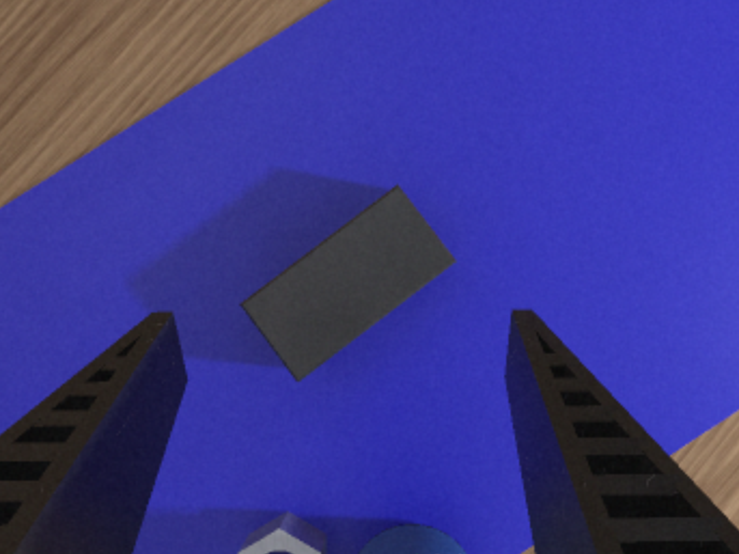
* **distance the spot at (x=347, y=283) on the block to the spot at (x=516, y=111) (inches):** 4.1
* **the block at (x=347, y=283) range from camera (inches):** 9.5
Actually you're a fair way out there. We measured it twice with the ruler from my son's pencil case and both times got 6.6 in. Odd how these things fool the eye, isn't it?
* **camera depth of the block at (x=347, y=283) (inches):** 6.6
